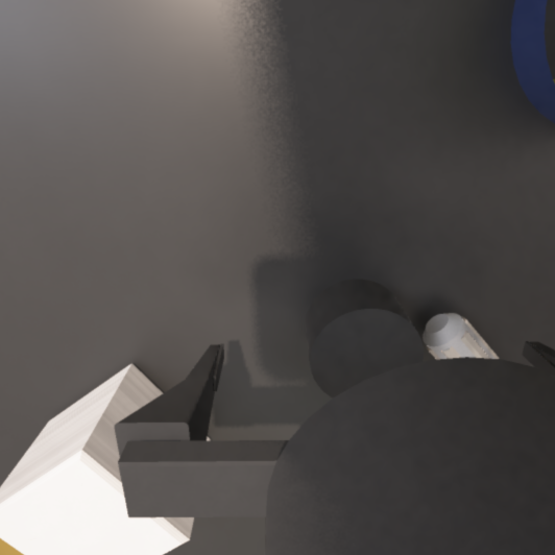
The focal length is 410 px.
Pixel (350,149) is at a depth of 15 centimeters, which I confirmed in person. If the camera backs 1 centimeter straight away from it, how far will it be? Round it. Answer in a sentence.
That comes to 16 centimeters.

